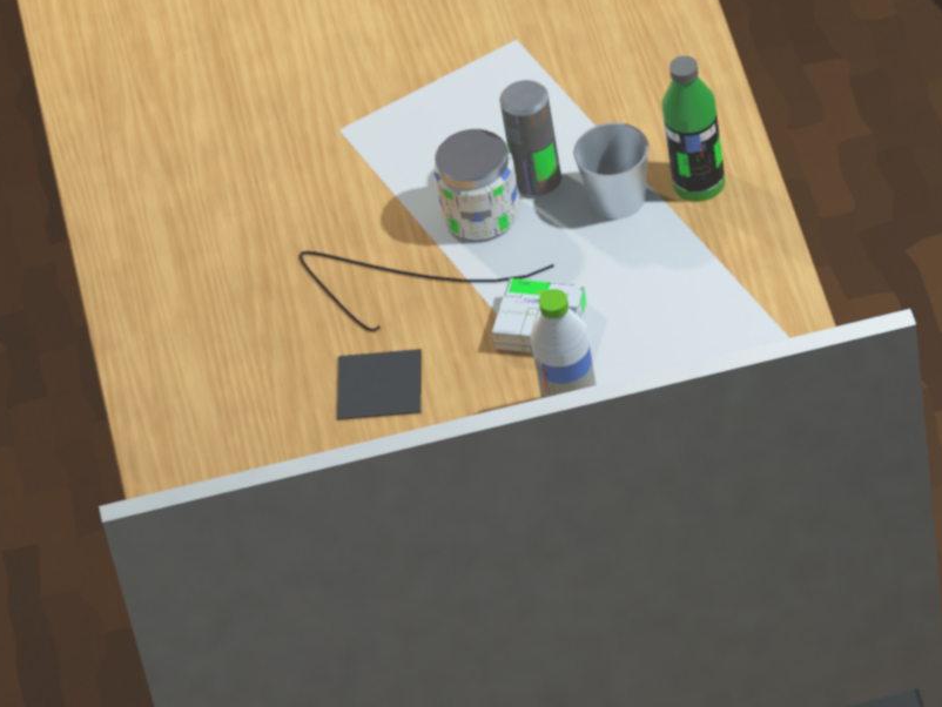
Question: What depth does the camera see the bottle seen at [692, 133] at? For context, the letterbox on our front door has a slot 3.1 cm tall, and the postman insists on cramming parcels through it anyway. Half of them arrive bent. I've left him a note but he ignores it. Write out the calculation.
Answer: Real span ≈ 5.6 cm
Opposite edges: (665, 132), (717, 124)
Apparent span = sqrt((717 - 665)^2 + (132 - 124)^2) = 53 px
Focal length ≈ 5050 px
Depth = focal length * real span / apparent span = 5050 * 5.6 / 53 = 533.6 cm
